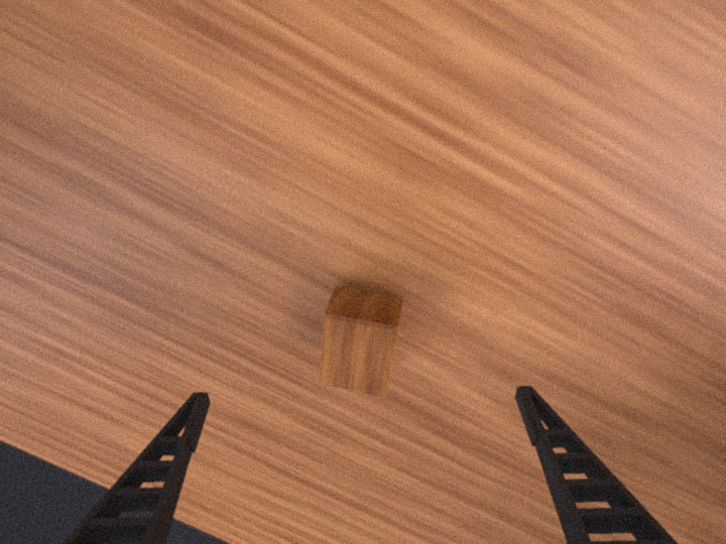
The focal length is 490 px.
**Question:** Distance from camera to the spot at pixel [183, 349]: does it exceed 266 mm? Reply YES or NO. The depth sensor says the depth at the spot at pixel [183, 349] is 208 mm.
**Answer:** NO

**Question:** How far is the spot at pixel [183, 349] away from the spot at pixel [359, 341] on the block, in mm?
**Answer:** Approx. 87 mm

